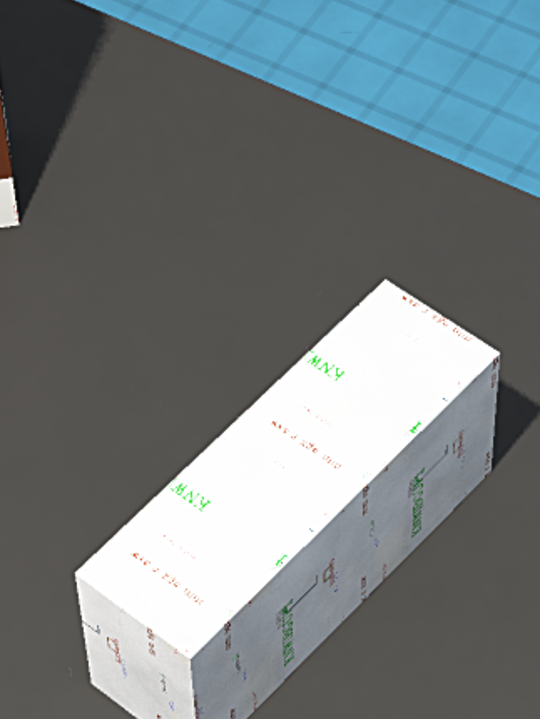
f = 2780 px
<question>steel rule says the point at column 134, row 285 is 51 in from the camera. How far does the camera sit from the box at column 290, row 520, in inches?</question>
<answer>43.6 in from the camera.</answer>
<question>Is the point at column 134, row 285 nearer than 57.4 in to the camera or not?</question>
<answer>yep</answer>
